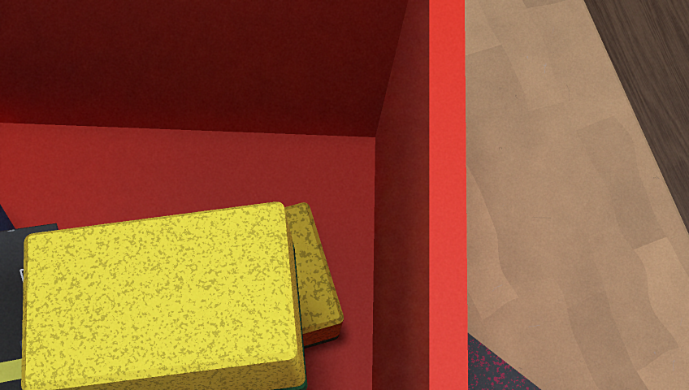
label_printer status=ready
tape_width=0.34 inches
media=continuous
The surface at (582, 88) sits 26 inches from the camera.
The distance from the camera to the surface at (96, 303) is 17 inches.
